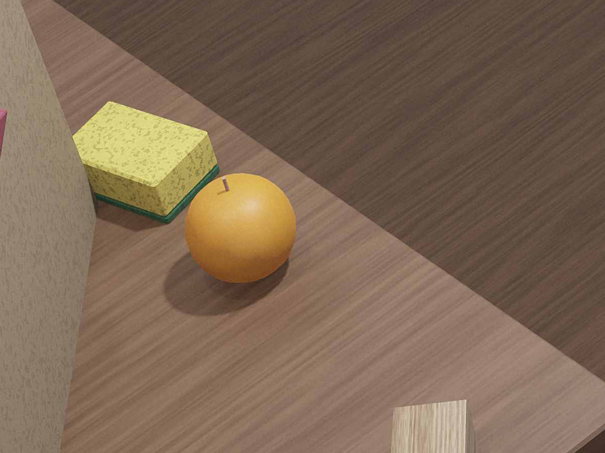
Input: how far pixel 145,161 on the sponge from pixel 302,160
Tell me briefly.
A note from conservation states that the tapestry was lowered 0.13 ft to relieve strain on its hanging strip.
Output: The Euclidean distance from pixel 145,161 on the sponge to pixel 302,160 measures 4.4 ft.
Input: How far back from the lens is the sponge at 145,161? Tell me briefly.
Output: The depth of the sponge at 145,161 is 5.3 ft.
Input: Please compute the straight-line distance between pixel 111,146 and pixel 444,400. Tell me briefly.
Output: As the crow flies, pixel 111,146 to pixel 444,400 is 1.1 ft.
